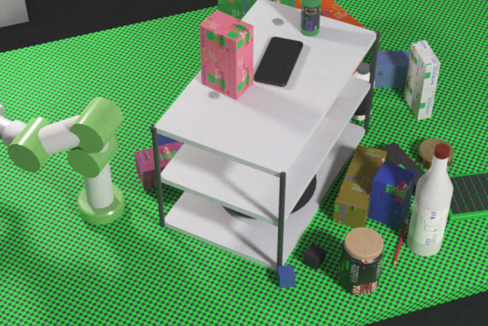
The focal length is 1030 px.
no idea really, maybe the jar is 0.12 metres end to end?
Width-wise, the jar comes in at 0.09 metres.
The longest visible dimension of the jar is 0.15 metres.
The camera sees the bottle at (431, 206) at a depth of 2.17 metres.
